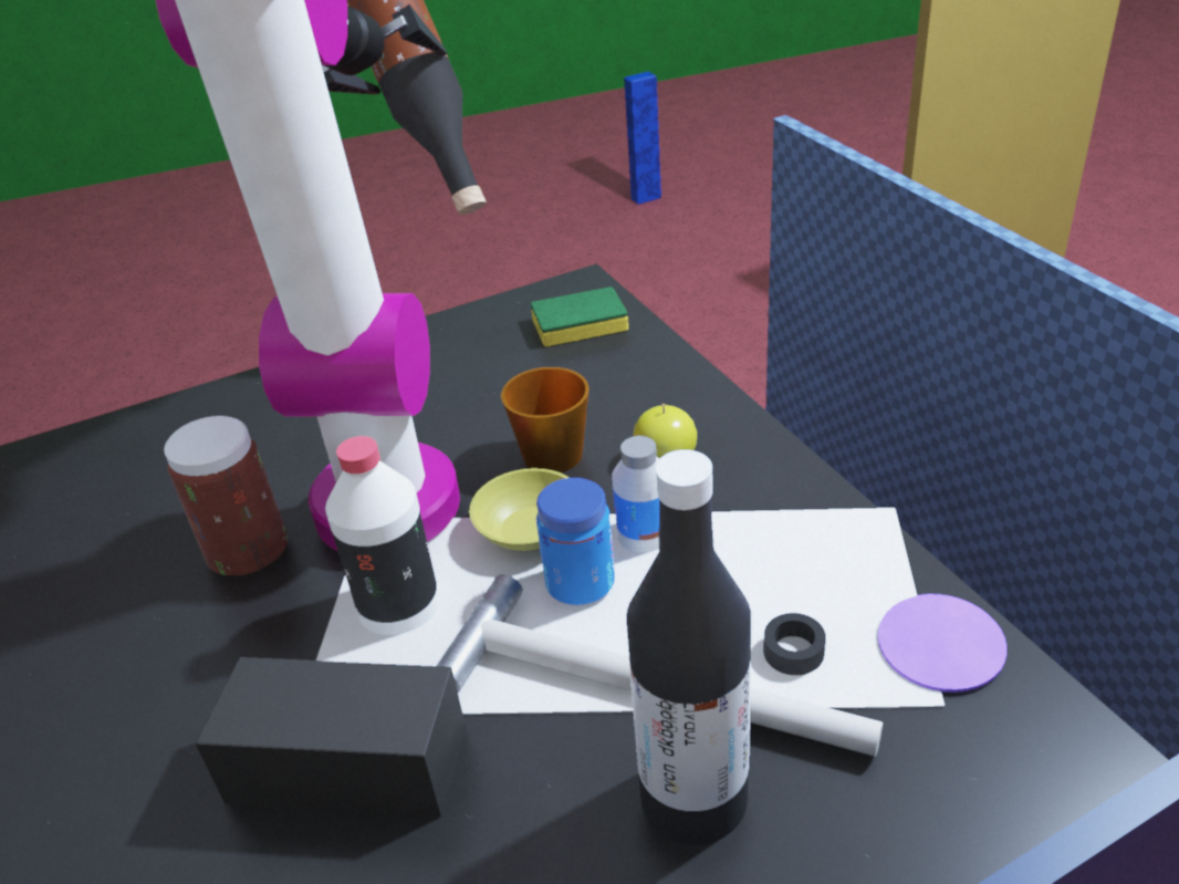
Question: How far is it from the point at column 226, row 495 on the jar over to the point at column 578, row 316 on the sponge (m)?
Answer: 0.476 m

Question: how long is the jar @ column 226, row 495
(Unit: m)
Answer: 0.142 m

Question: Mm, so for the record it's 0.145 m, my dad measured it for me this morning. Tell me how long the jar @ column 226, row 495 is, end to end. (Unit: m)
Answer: 0.145 m

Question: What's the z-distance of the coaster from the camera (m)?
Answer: 0.866 m

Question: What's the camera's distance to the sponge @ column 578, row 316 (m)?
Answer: 1.26 m

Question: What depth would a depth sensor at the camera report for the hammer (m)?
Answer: 0.834 m

